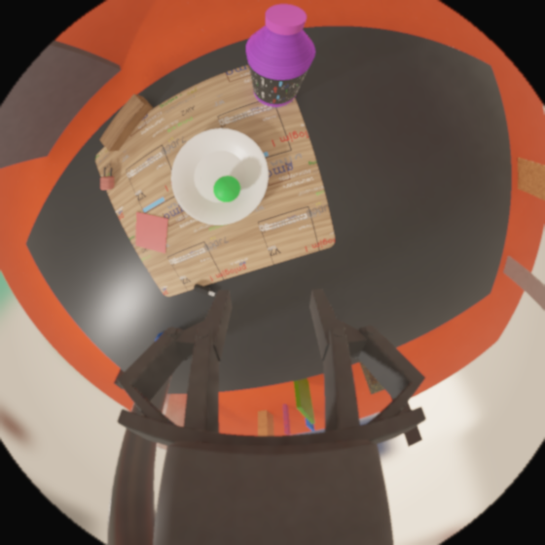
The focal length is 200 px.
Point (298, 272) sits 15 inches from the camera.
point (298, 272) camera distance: 15 inches
